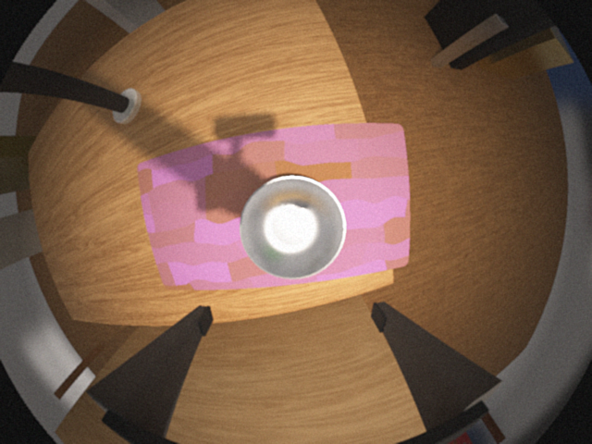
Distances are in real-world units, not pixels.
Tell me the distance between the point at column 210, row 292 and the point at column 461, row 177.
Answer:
149.5 cm
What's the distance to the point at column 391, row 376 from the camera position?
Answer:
43 cm
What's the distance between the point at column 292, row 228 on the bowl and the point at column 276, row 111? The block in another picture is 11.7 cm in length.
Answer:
22.6 cm
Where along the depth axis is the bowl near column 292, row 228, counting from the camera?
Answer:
38.5 cm
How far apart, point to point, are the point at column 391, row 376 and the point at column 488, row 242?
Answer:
149.1 cm
